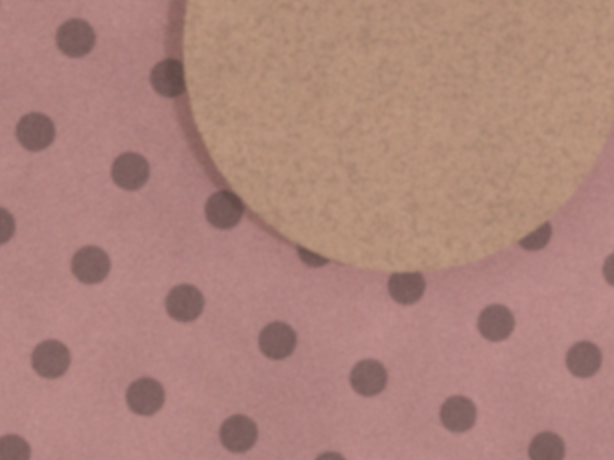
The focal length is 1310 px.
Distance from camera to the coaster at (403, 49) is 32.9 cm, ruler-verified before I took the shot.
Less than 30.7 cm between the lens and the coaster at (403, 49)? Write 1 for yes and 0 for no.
0
